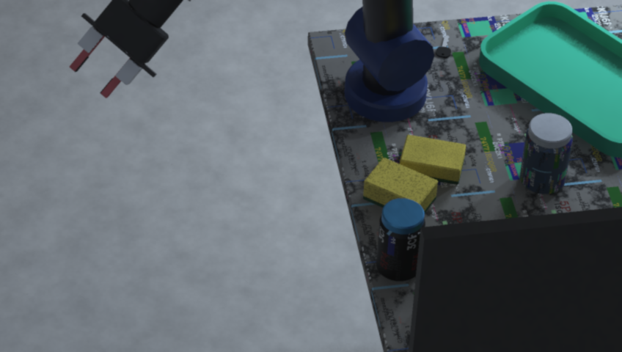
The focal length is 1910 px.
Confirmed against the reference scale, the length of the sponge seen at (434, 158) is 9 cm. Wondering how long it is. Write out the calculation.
Actual span ~ 9.0 cm (your figure)
So the length is 9.0 cm.
